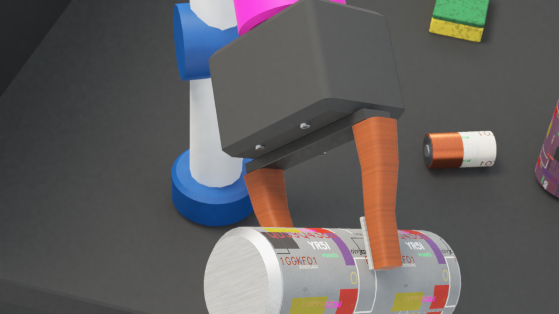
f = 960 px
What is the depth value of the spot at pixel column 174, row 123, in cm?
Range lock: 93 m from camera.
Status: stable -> It looks closer to 92.9cm, so I'd double-check that 93 m.
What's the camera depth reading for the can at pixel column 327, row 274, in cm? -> ~43.2cm
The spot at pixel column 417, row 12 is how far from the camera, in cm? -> ~109.8cm
